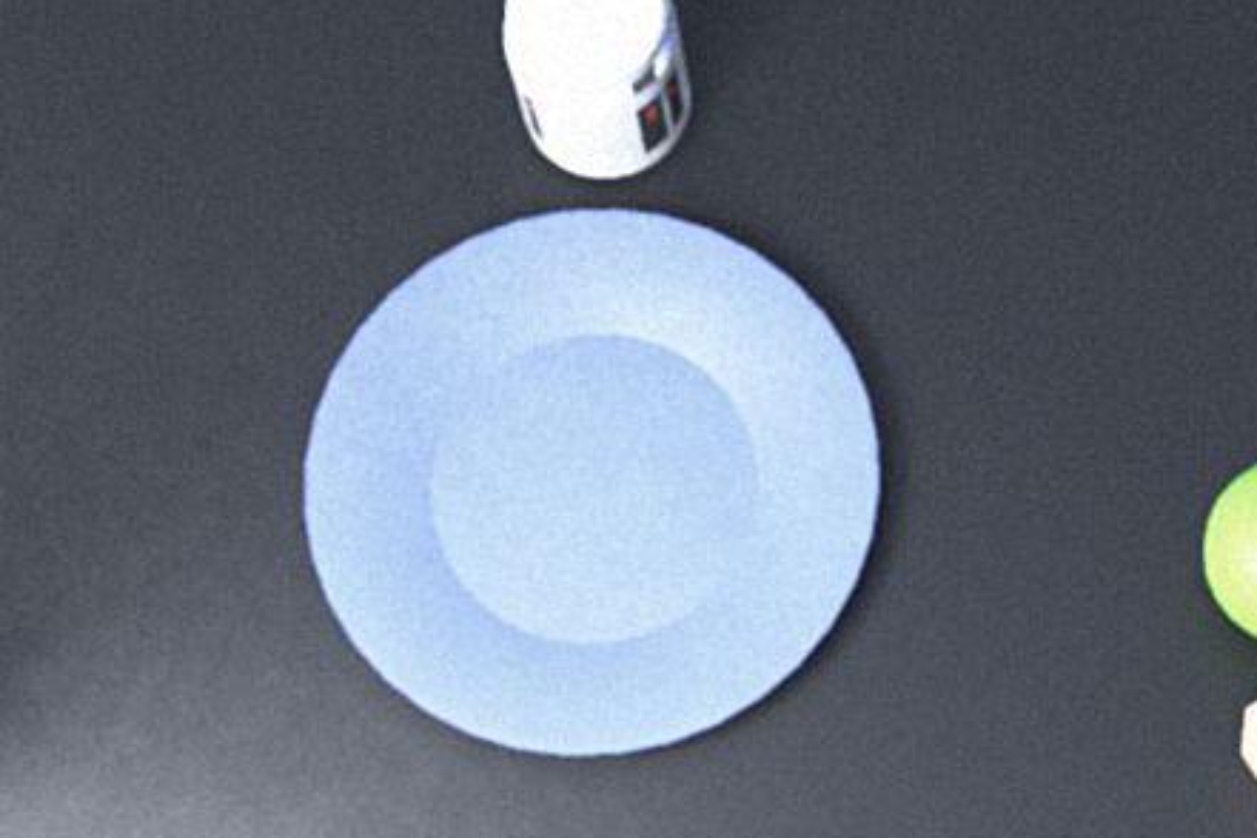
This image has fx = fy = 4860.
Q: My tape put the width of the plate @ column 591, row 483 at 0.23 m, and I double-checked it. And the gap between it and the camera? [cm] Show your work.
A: Real size: about 23.0 cm (as stated)
Opposite edges: (306, 483), (876, 483)
Apparent size = 876 - 306 = 570 px
Depth = focal length * real size / apparent size = 4860 * 23.0 / 570 = 196.1 cm
